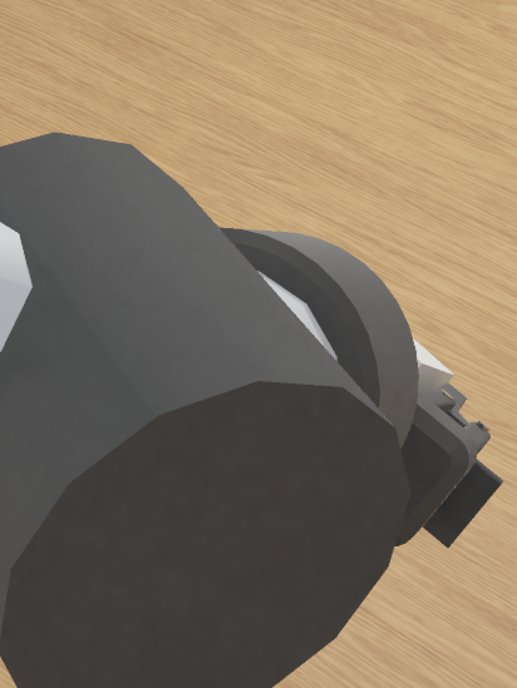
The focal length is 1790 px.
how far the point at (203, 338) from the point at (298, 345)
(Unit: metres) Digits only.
0.018
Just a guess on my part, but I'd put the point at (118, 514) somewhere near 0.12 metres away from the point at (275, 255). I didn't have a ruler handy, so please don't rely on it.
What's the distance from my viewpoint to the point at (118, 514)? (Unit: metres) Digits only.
0.282
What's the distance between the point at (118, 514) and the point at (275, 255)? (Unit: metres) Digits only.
0.122
